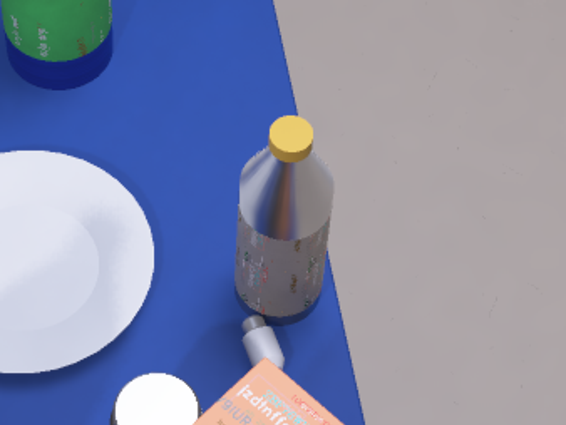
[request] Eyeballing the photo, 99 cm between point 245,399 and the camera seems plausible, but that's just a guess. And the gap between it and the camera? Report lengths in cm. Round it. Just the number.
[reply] 122
